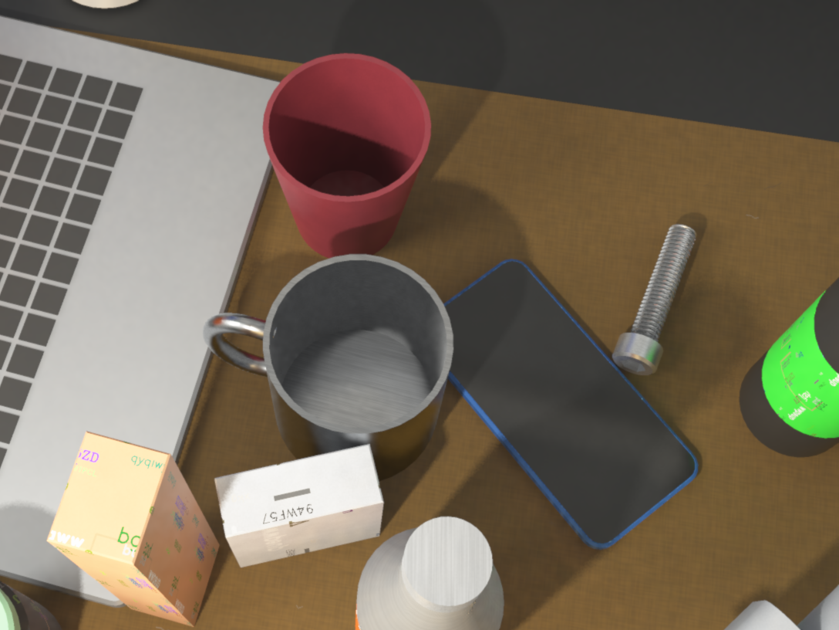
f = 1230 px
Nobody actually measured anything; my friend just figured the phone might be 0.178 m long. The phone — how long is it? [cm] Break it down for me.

Distance from the camera ≈ 66.6 cm
Edge pixels: (464, 288), (651, 513)
Apparent size = √((651 - 464)² + (513 - 288)²) = 293 px
True size = distance from the camera × apparent size / focal length = 66.6 × 293 / 1230 = 15.9 cm
